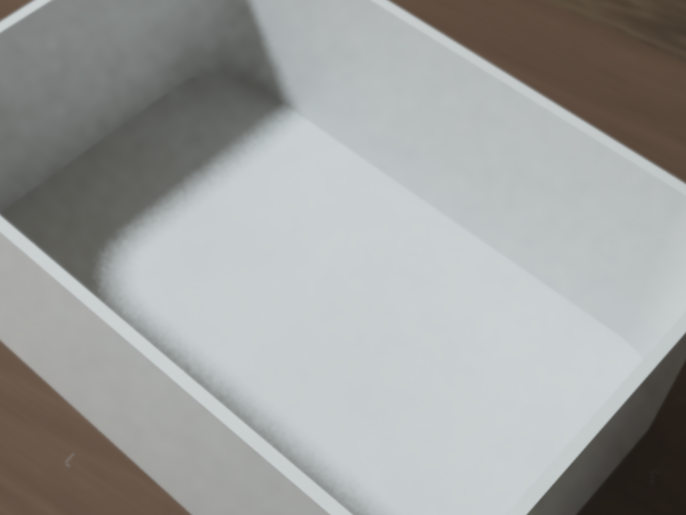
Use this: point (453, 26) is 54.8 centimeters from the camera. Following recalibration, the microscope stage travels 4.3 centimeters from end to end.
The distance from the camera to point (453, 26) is 54.8 centimeters.
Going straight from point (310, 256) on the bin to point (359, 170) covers 4.8 centimeters.
